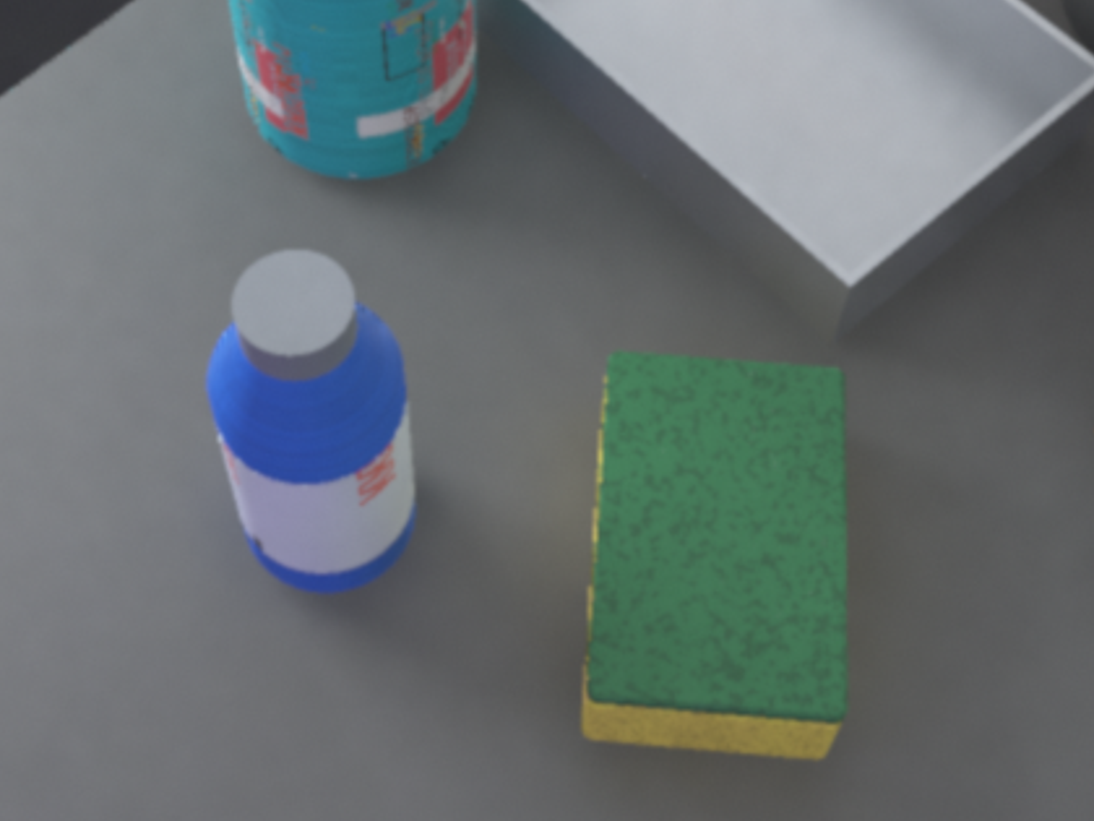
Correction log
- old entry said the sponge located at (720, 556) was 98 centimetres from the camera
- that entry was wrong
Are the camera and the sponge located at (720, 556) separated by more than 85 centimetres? no
